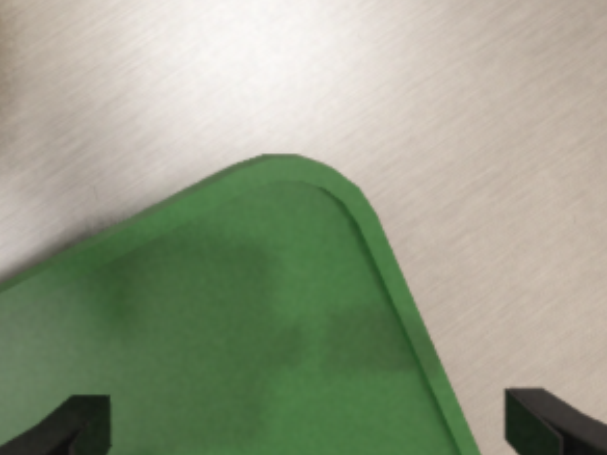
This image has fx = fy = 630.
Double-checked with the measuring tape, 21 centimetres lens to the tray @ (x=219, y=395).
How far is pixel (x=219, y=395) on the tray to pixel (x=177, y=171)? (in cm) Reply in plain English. Straight line: 7.7 centimetres.
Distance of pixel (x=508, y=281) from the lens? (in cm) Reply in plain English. It's 23.2 centimetres away.
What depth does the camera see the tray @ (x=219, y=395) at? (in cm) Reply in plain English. That's 21 centimetres.
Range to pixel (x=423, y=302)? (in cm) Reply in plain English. 22.5 centimetres.
